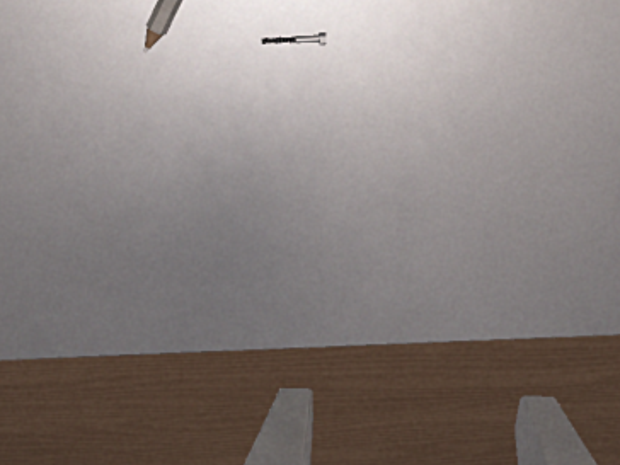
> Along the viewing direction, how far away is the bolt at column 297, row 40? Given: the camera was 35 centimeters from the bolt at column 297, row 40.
35 centimeters
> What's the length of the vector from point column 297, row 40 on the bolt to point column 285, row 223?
roughly 8.6 centimeters
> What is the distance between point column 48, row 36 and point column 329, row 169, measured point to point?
roughly 13 centimeters
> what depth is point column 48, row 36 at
roughly 34.6 centimeters
